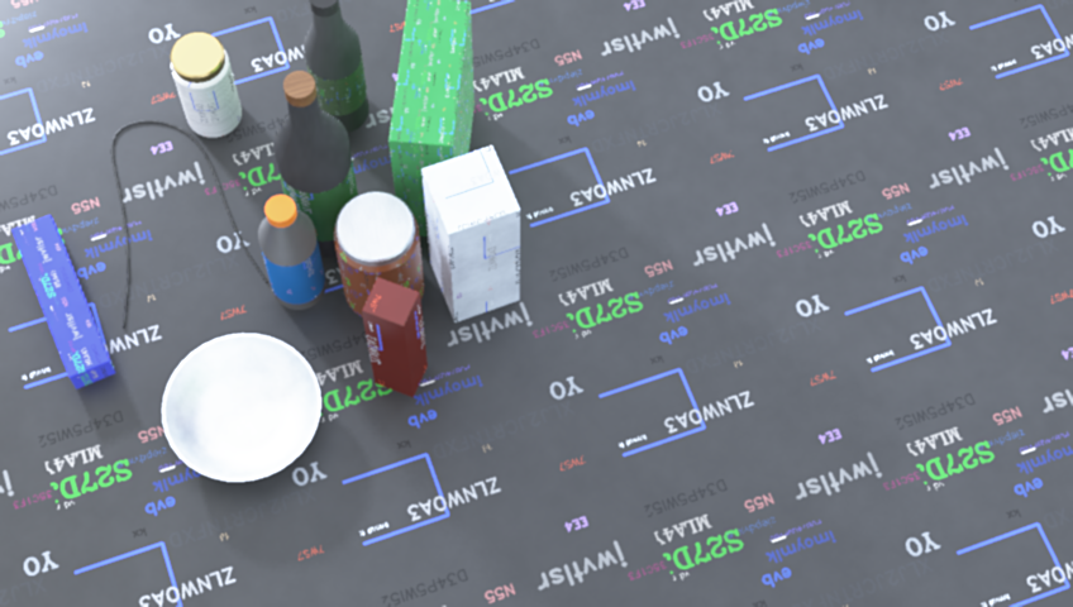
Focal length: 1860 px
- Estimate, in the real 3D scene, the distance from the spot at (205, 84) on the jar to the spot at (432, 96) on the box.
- ~0.27 metres
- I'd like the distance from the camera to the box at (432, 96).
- ~1.87 metres
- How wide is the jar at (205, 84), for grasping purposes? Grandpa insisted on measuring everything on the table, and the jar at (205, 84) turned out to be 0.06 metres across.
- 0.06 metres
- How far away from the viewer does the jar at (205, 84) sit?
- ~2 metres
